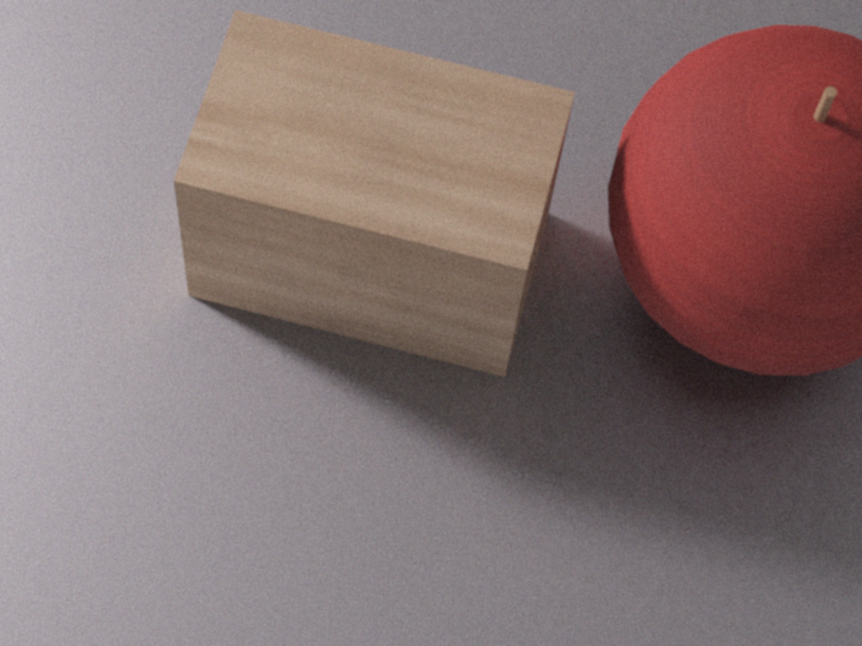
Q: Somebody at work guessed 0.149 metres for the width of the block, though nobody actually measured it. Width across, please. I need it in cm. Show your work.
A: Depth ≈ 44.9 cm
Endpoints: (187, 143), (542, 235)
Apparent span = √((542 - 187)² + (235 - 143)²) = 367 px
Focal length ≈ 2040 px
Real span = depth × apparent span / focal length = 44.9 × 367 / 2040 = 8.1 cm
